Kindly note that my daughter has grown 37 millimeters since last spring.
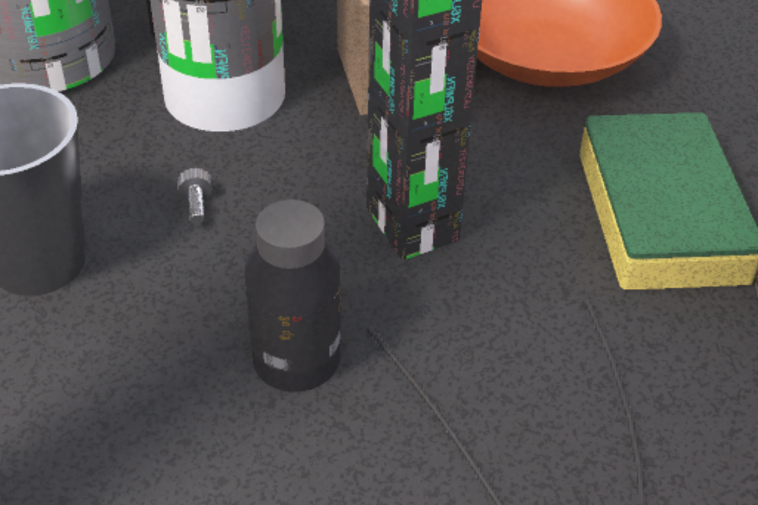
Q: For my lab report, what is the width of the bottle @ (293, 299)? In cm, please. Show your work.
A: Distance from the camera ~ 49.7 cm
Edge pixels: (248, 297), (339, 294)
Apparent size = sqrt((339 - 248)**2 + (297 - 294)**2) = 91 px
Focal length ~ 1110 px
True size = distance from the camera * apparent size / focal length = 49.7 * 91 / 1110 = 4.1 cm
